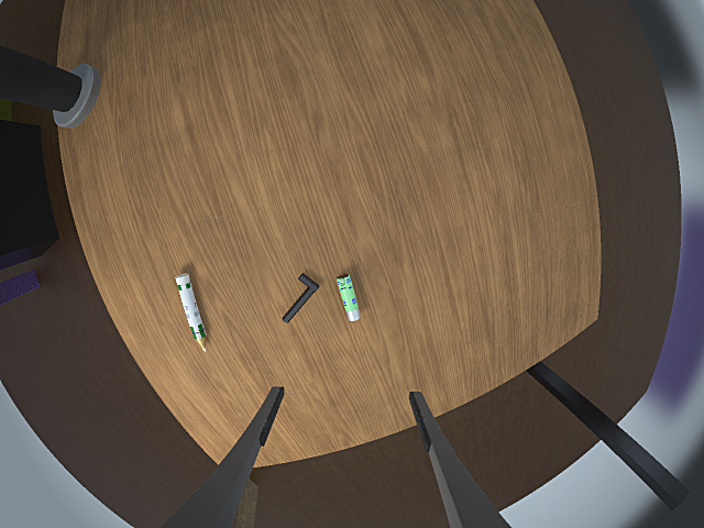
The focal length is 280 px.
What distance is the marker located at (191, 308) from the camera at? I'd say 0.265 metres.
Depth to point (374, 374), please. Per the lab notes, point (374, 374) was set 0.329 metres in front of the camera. 0.329 metres from the camera.
